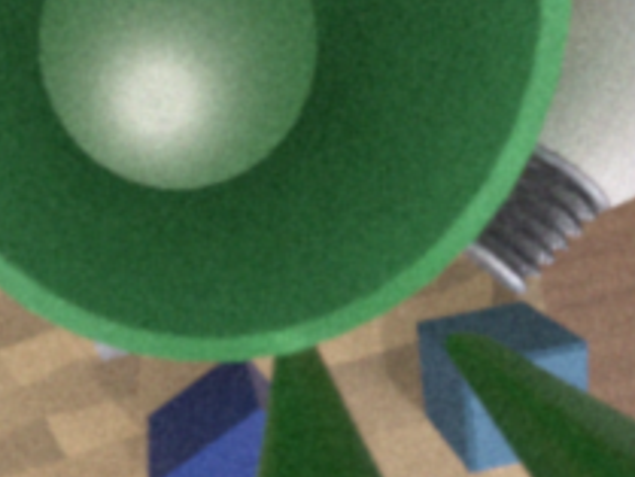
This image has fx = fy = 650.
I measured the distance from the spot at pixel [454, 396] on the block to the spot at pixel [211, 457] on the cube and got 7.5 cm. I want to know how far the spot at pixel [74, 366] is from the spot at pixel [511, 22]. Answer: 16.4 cm
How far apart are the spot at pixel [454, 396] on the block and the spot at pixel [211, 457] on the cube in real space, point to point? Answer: 7.5 cm
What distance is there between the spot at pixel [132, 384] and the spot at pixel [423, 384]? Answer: 9.8 cm
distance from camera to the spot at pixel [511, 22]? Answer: 9.3 cm
